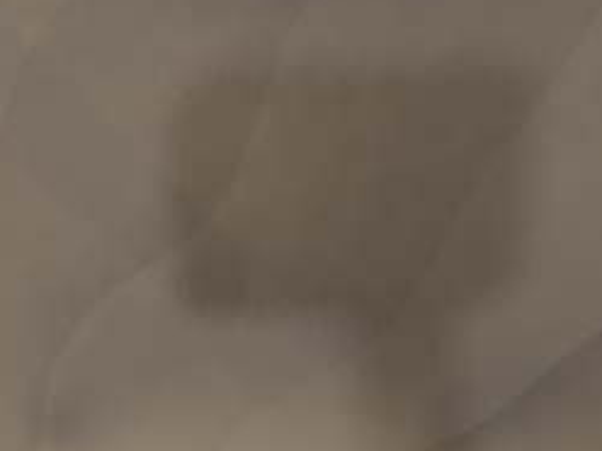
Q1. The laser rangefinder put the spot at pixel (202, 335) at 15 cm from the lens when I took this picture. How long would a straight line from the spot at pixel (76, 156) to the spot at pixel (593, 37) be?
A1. 10.6 cm

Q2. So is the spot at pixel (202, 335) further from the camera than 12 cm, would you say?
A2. Yes

